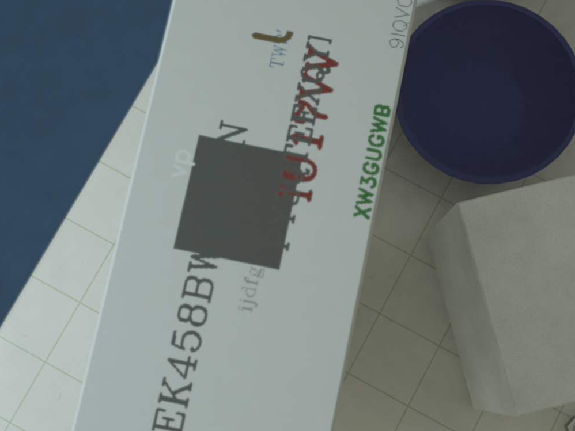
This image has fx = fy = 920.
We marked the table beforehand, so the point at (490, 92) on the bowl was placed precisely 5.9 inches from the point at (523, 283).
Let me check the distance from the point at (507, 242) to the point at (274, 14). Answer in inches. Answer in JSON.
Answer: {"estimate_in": 8.7}
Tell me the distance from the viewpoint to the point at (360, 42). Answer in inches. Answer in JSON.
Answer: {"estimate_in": 8.7}
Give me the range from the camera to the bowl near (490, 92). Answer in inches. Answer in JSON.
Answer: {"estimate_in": 20.4}
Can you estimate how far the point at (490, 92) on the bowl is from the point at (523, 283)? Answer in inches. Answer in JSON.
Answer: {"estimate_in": 5.9}
